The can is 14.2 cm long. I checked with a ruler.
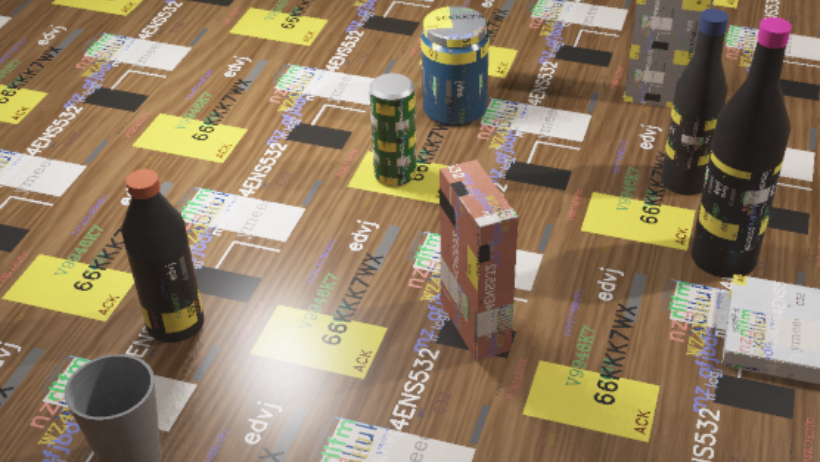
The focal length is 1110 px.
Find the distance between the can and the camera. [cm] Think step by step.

Actual span ≈ 14.2 cm (as stated)
Edges: (390, 74), (396, 184)
Apparent span = sqrt((396 - 390)^2 + (184 - 74)^2) = 110 px
Depth = focal length * actual span / apparent span = 1110 * 14.2 / 110 = 143.3 cm
